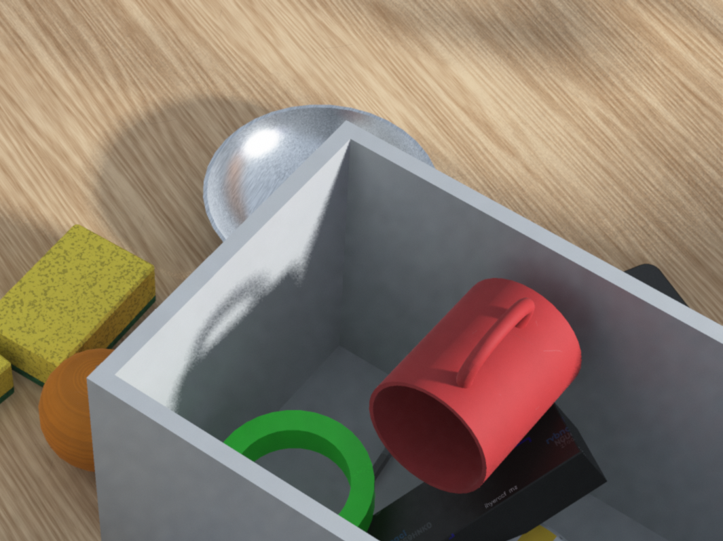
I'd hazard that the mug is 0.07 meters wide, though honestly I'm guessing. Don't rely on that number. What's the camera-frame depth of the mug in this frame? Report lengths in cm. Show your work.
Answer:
Physical span ≈ 8.5 cm
Edges: (423, 338), (529, 430)
Span in the image = √((529 − 423)² + (430 − 338)²) = 140 px
Focal length ≈ 2250 px
Depth = focal length × physical span / span in the image = 2250 × 8.5 / 140 = 136.6 cm
